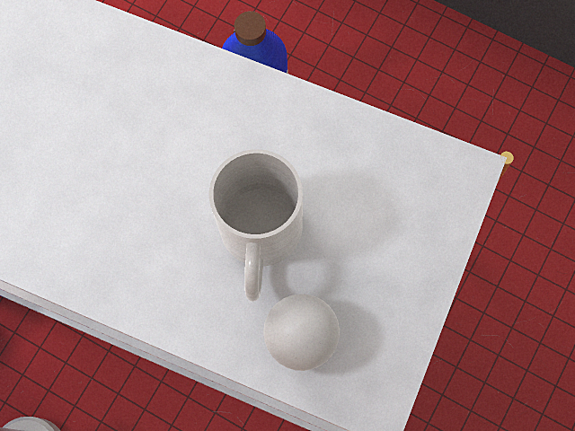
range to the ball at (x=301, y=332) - 62.5cm
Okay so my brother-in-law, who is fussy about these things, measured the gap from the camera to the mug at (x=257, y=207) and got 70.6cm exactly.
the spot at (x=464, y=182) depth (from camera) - 71.3cm
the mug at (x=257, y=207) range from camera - 70.6cm
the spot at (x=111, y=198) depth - 71.4cm
